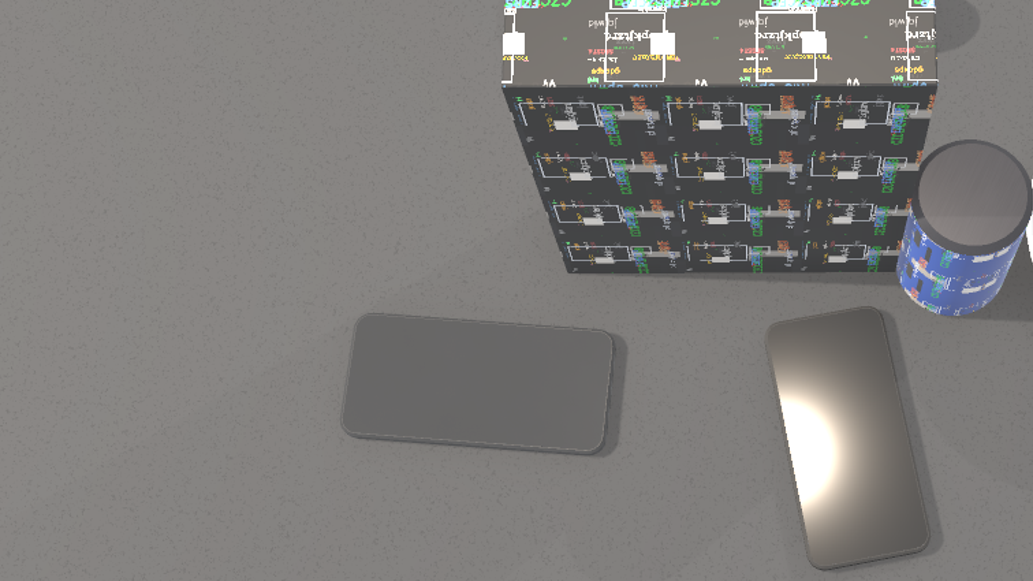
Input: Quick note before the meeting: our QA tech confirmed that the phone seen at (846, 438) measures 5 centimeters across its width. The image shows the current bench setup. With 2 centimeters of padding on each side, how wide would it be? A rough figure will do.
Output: 9 centimeters
